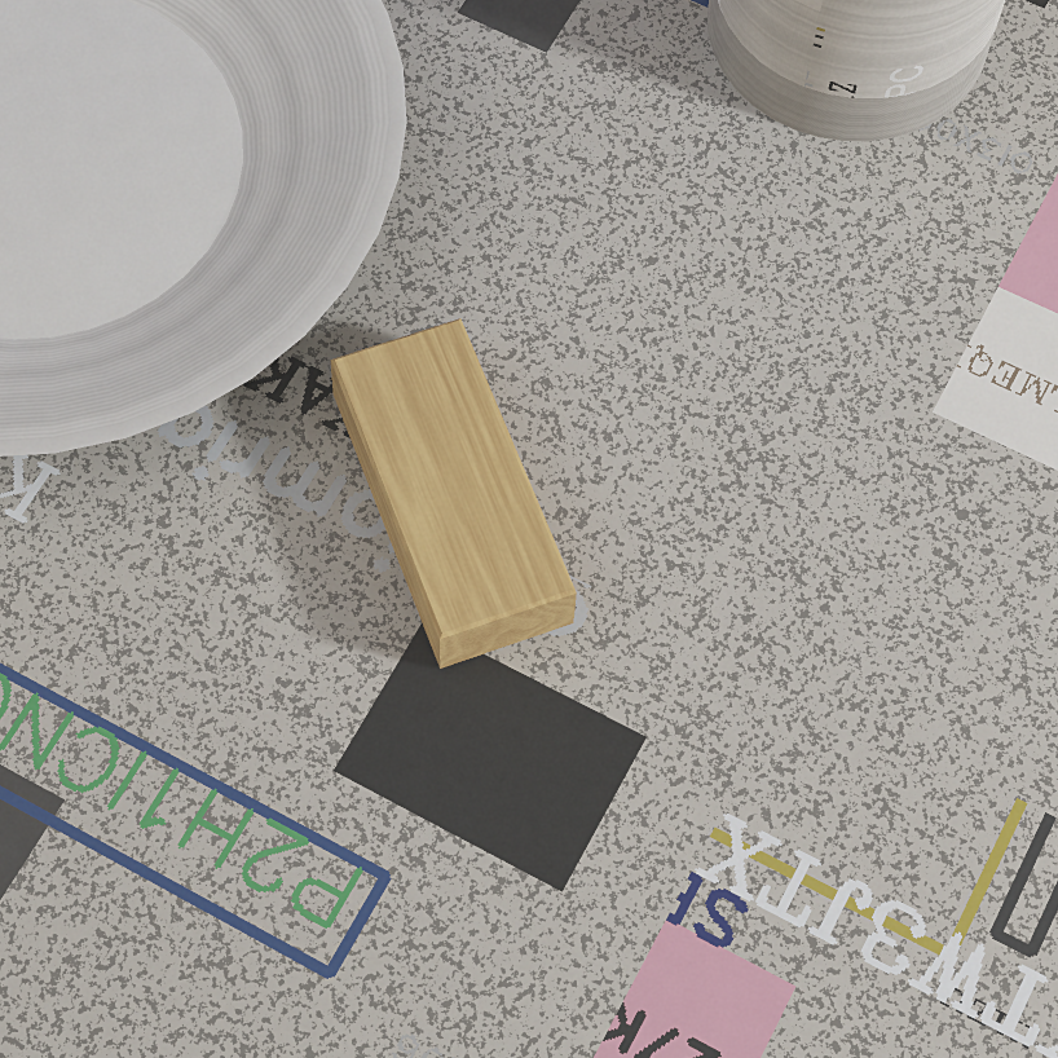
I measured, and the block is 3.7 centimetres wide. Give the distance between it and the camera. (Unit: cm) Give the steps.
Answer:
Physical size = 3.7 cm, as given
Edges: (381, 519), (521, 464)
Size in pixels = √((521 − 381)² + (519 − 464)²) = 150 px
Focal length ≈ 2590 px
Depth = focal length × physical size / size in pixels = 2590 × 3.7 / 150 = 63.9 cm
